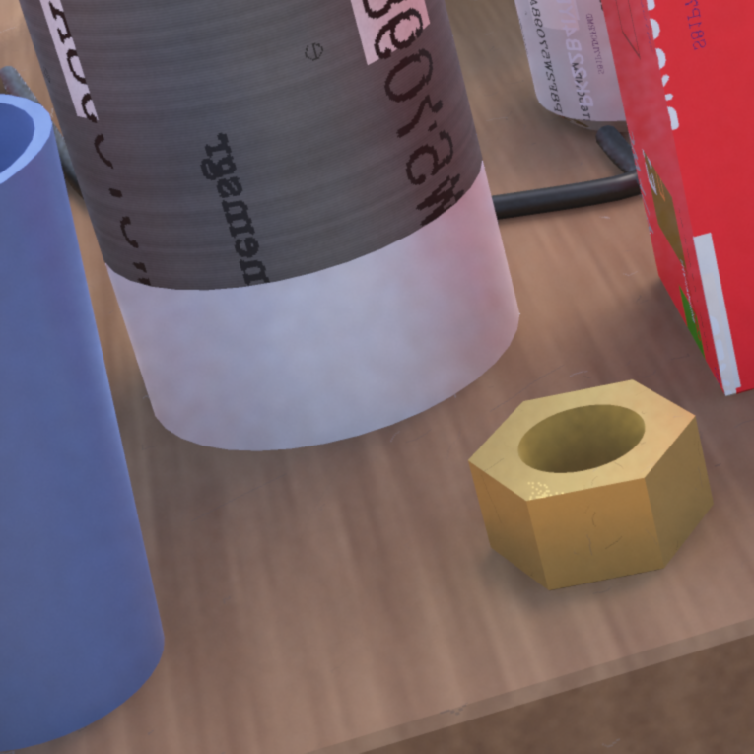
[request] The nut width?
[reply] Just about 44mm.
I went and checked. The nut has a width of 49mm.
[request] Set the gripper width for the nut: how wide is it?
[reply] 49mm
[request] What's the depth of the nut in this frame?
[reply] The depth is 494mm.
